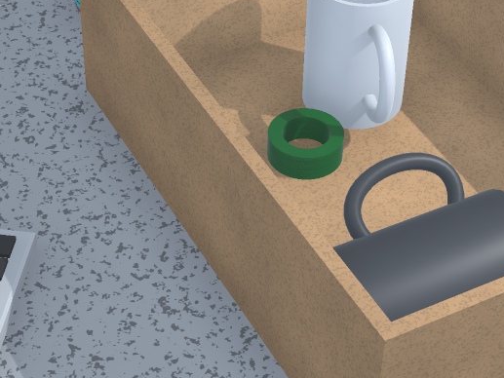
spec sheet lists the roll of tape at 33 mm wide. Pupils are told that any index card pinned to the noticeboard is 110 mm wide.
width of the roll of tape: 33 mm
